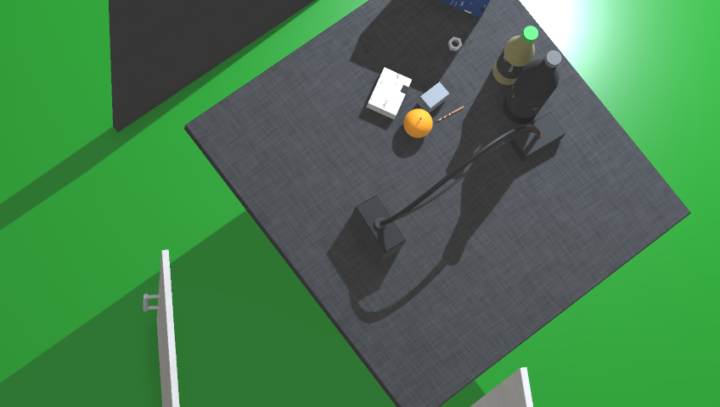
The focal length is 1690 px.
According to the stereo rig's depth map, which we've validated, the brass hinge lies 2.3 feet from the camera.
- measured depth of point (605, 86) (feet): 14.1
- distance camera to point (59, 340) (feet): 12.9
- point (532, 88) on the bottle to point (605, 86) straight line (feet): 3.1
